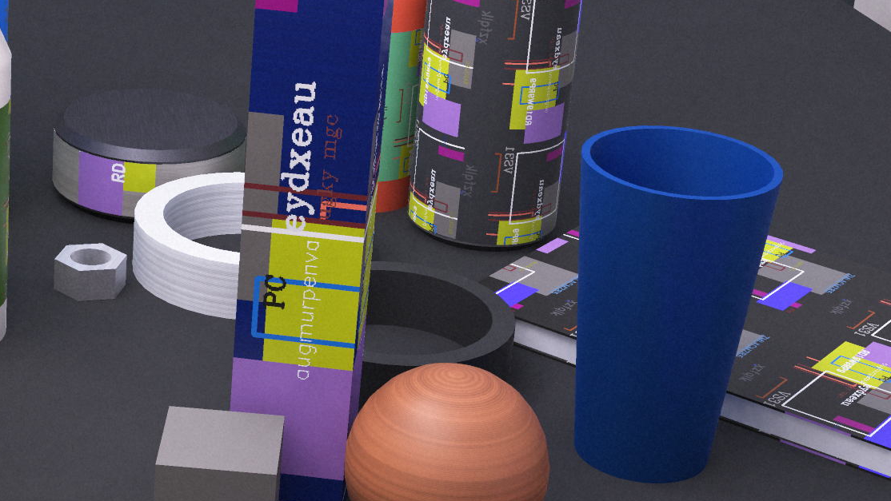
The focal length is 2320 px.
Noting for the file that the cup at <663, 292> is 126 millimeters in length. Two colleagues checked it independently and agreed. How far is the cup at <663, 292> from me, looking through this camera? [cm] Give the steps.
Physical span: about 12.6 cm, as given
Edge pixels: (673, 482), (682, 128)
Span in the image = sqrt((682 - 673)^2 + (482 - 128)^2) = 354 px
Depth = focal length * physical span / span in the image = 2320 * 12.6 / 354 = 82.6 cm
